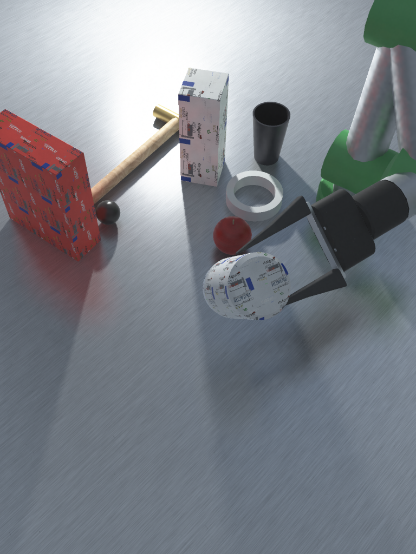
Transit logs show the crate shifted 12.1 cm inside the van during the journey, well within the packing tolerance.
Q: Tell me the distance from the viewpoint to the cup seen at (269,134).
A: It's roughly 113.5 cm from the lens.
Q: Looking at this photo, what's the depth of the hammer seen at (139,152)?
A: I'd say 118.7 cm.
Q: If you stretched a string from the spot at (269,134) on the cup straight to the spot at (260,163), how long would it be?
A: roughly 8.2 cm
